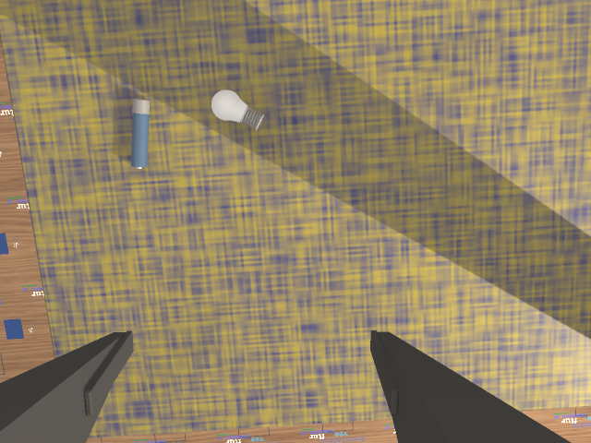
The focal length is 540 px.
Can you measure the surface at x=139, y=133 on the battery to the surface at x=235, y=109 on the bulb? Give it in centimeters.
6.5 cm
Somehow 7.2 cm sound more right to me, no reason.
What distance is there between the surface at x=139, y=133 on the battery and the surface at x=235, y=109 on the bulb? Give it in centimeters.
6.5 cm
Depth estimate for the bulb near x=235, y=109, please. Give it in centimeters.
34.4 cm
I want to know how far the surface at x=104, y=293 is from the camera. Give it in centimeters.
38.7 cm
